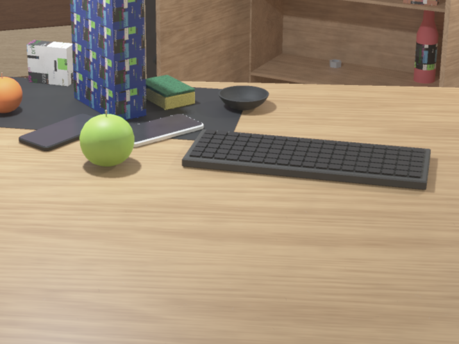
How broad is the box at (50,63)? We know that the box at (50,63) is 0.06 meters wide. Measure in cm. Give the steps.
Real span = 6.0 cm (your figure)
There's nothing to calculate: the width is 6.0 cm.
